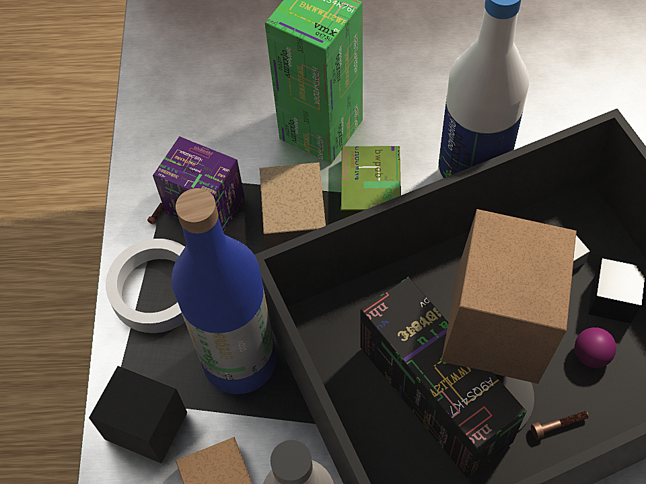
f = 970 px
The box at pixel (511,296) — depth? 80.6 centimetres
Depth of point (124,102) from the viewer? 116.1 centimetres
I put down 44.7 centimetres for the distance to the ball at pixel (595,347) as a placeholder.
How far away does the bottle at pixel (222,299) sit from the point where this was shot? 80.3 centimetres
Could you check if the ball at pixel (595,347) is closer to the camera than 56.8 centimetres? no
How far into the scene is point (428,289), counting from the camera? 102.1 centimetres
